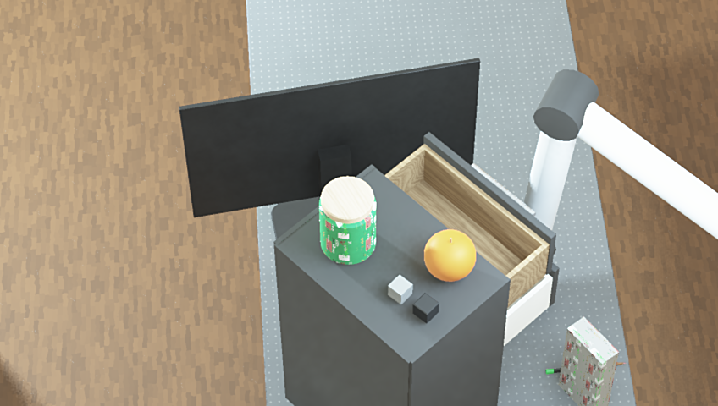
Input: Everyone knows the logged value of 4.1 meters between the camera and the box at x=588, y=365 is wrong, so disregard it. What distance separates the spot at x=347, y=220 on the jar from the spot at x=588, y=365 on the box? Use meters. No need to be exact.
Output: Roughly 0.6 meters.
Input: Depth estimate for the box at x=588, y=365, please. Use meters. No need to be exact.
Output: Roughly 3.3 meters.
